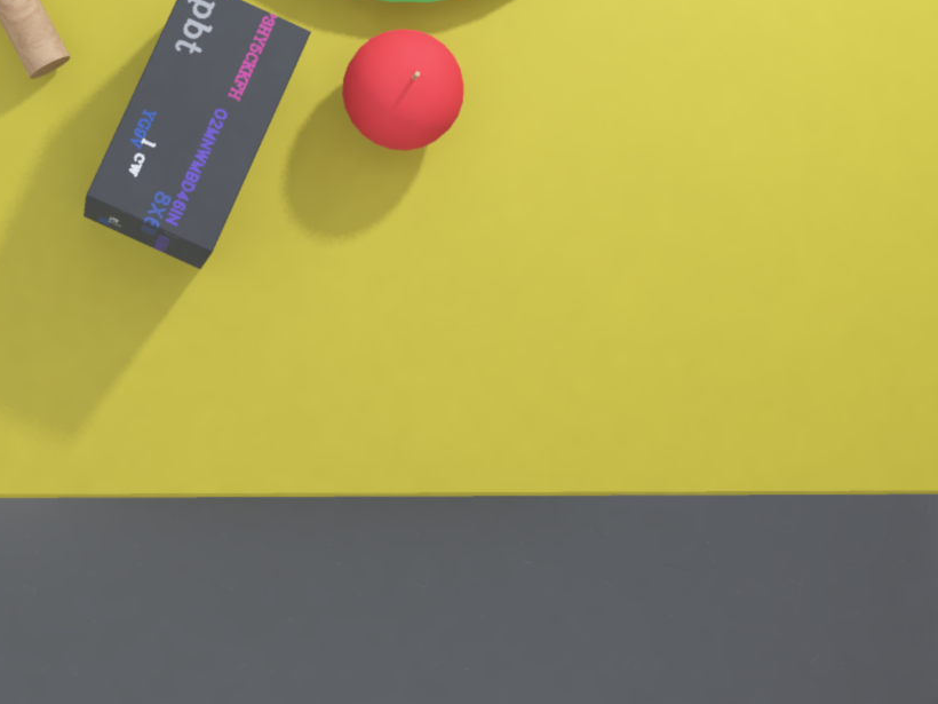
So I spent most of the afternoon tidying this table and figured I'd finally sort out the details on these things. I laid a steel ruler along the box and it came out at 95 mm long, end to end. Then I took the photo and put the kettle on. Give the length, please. 95 mm.
